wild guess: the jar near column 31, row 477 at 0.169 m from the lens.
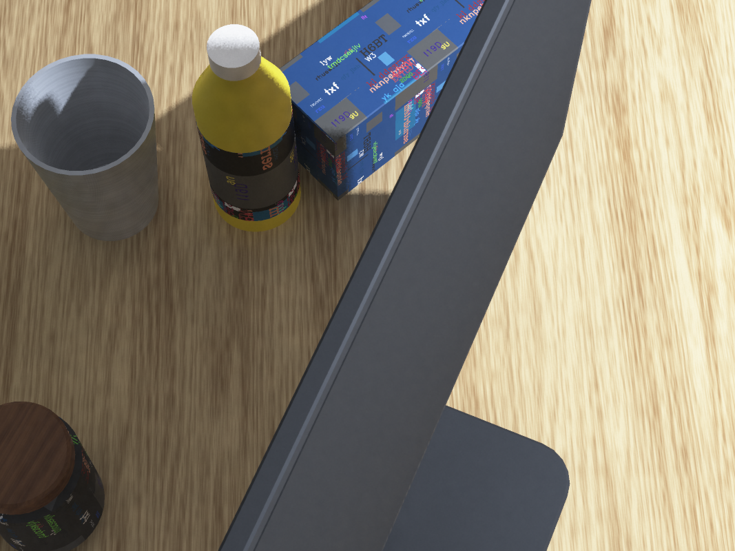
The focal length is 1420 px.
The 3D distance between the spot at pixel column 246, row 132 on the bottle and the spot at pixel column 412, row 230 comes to 0.368 m.
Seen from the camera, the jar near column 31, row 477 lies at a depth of 0.769 m.
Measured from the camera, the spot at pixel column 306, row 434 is 0.439 m away.
